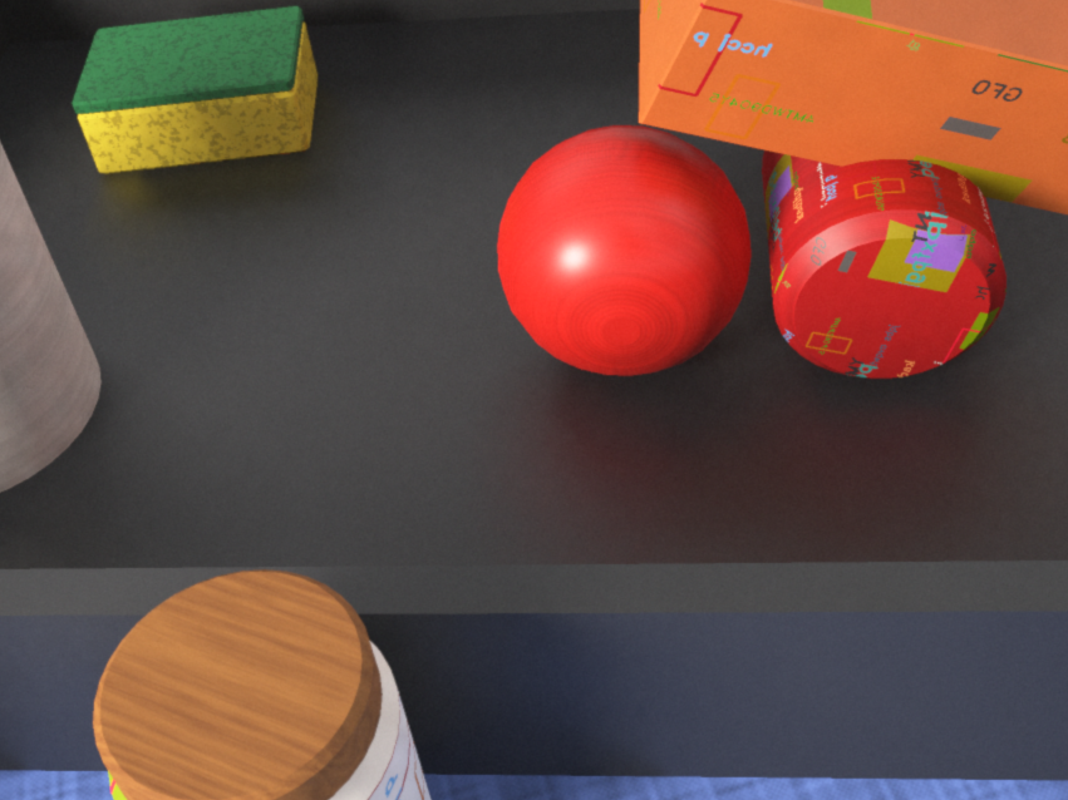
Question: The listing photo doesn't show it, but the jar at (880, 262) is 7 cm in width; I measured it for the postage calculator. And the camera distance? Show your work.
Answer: Actual size ≈ 7.0 cm, as given
Edge pixels: (769, 264), (1002, 264)
Size in pixels = 1002 - 769 = 233 px
Focal length ≈ 1400 px
Distance = focal length · actual size / size in pixels = 1400 · 7.0 / 233 = 42.1 cm
